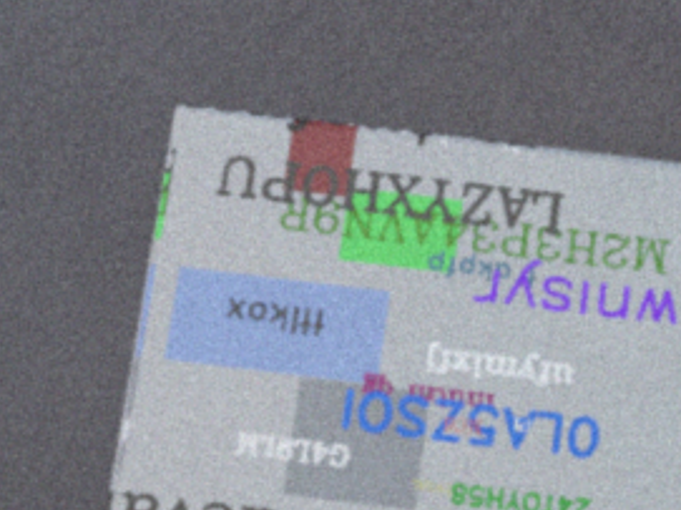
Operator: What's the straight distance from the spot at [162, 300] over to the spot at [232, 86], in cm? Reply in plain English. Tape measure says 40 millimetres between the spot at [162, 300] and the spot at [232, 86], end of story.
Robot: The direct distance between the spot at [162, 300] and the spot at [232, 86] works out to 4 cm.
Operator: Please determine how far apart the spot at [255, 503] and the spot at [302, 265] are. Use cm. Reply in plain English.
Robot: In the real scene, the spot at [255, 503] and the spot at [302, 265] are separated by 2.2 cm, point to point.
